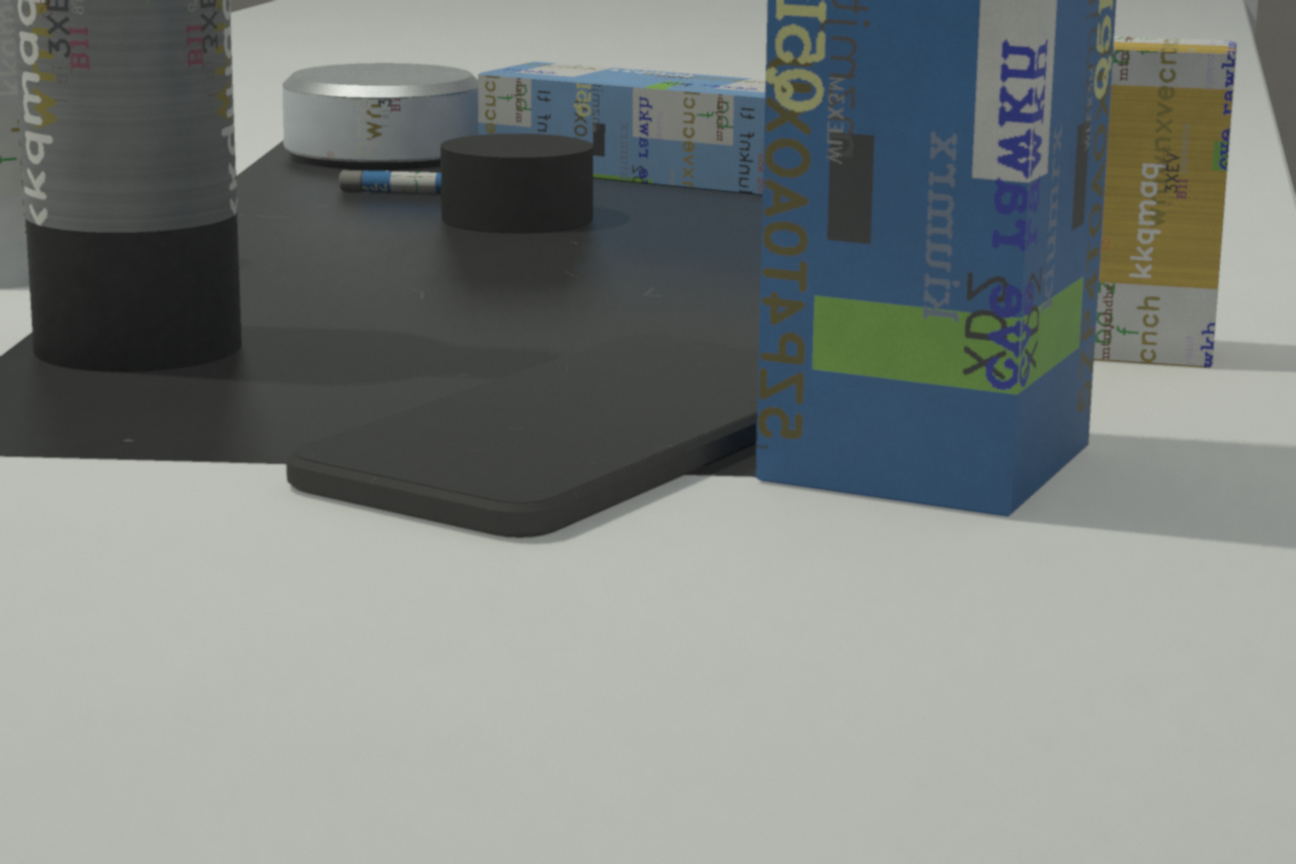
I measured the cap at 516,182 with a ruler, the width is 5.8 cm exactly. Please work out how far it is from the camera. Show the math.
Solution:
Real size = 5.8 cm (given)
Endpoints: (440, 183), (592, 183)
Size in pixels = 592 - 440 = 152 px
Focal length ≈ 2430 px
Depth = focal length × real size / size in pixels = 2430 × 5.8 / 152 = 92.7 cm
